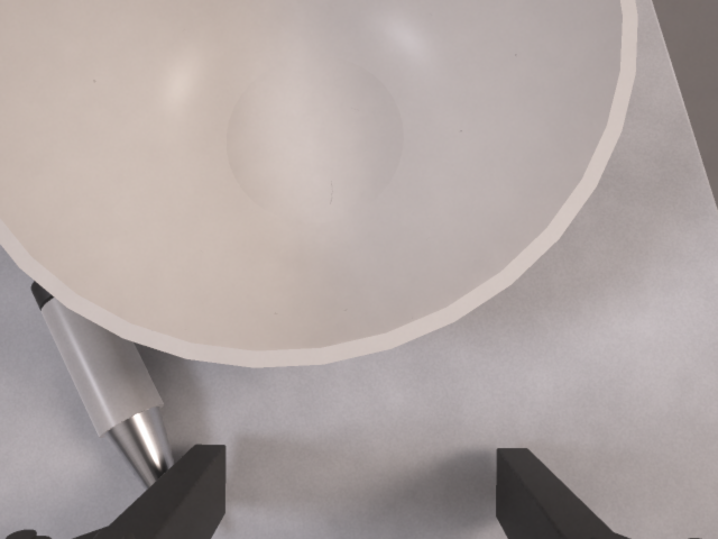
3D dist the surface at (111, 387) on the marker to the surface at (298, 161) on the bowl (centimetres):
8.5
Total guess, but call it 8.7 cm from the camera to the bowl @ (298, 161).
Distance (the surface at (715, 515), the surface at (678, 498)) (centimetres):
1.1
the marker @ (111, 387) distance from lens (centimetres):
14.2
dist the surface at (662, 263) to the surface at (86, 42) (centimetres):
17.8
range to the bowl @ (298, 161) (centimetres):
16.7
